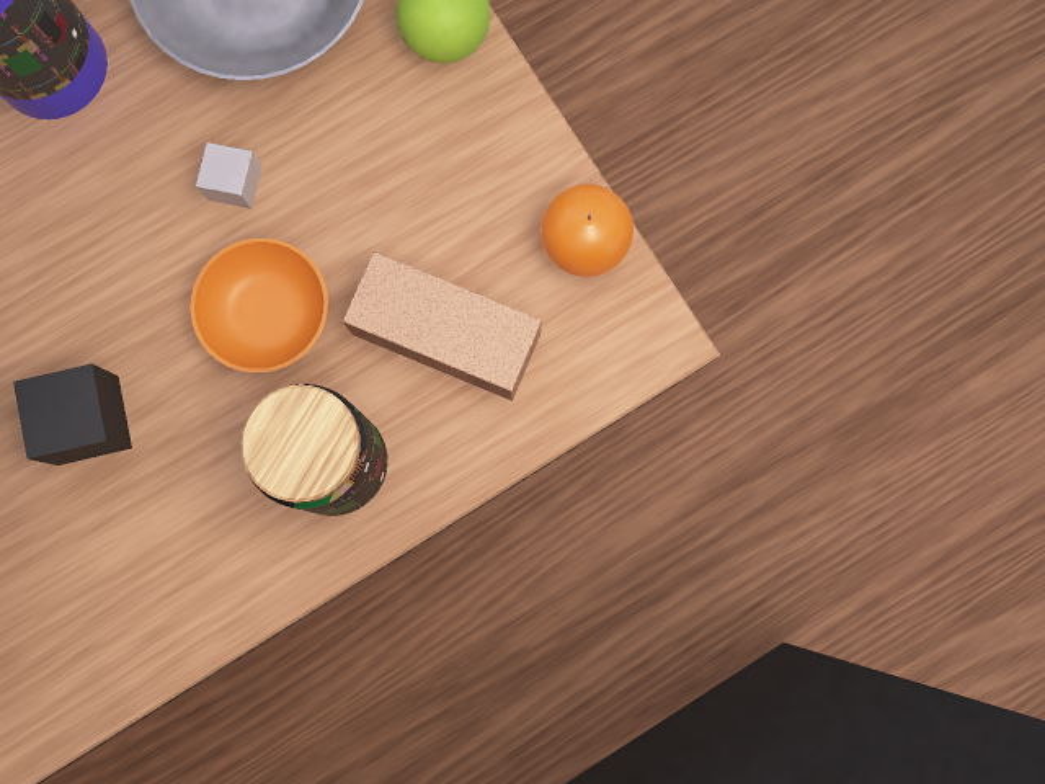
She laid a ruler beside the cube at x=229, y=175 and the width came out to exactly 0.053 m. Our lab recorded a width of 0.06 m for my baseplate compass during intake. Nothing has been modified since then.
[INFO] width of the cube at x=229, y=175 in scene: 0.053 m
